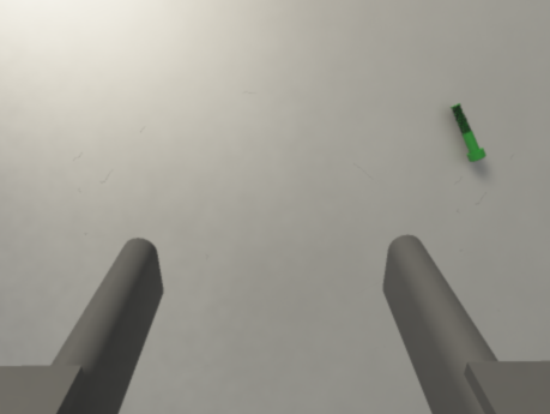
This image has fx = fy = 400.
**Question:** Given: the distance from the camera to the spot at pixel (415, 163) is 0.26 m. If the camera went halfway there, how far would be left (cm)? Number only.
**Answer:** 13

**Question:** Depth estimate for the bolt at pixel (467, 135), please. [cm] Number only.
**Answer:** 25.5

